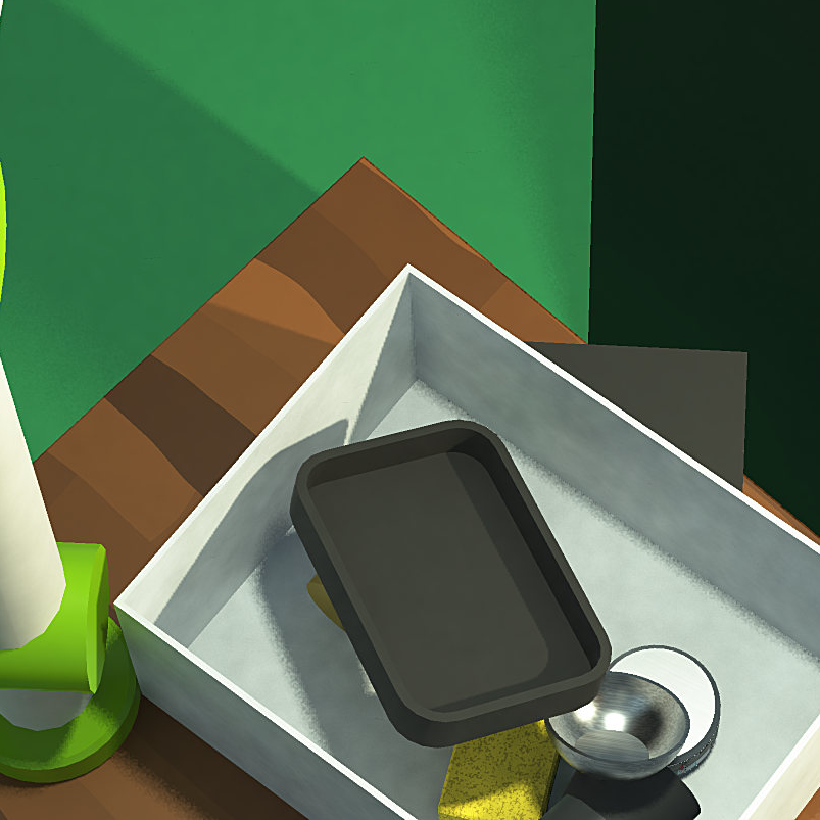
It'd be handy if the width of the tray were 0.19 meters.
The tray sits 2.24 meters from the camera.
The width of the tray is 0.15 meters.
